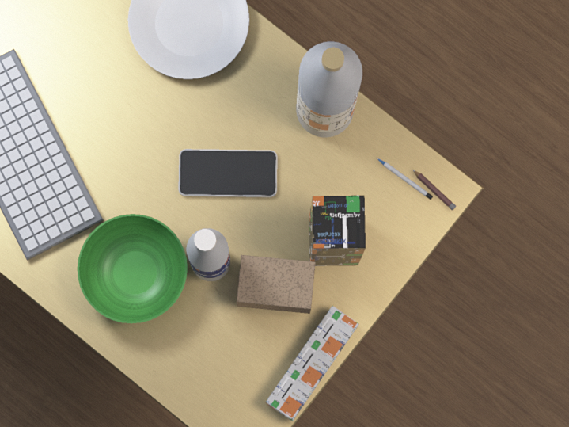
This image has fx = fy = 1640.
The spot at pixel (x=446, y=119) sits 10.7 ft from the camera.
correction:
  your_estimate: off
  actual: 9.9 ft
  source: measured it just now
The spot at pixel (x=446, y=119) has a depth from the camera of 9.9 ft.
